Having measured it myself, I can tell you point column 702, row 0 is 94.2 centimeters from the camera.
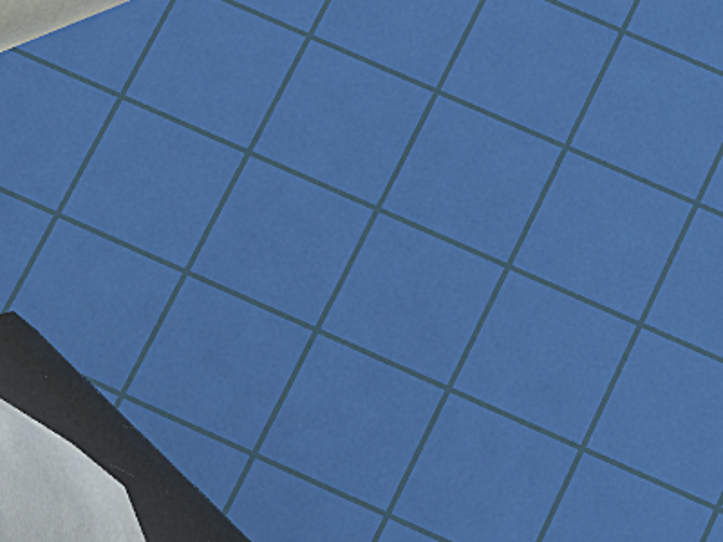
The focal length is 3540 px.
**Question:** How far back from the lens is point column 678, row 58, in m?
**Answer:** The camera sees point column 678, row 58 at a depth of 0.936 metres.

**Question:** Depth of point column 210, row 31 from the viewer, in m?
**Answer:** The depth of point column 210, row 31 is 0.935 metres.

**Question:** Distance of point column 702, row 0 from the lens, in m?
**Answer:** Along the camera's viewing axis, point column 702, row 0 is 0.942 metres out.

